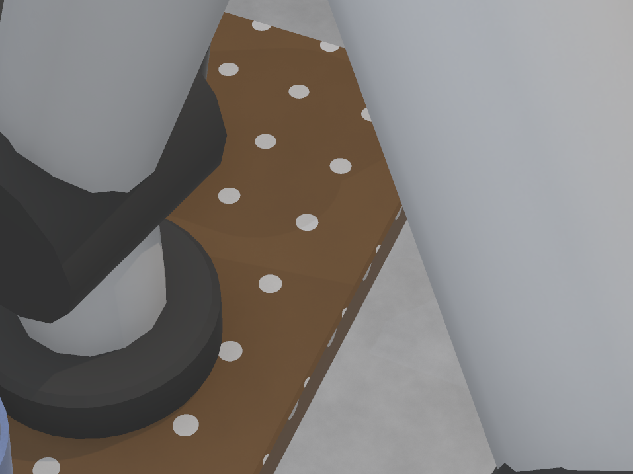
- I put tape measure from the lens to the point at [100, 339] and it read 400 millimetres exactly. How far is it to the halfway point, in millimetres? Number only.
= 200
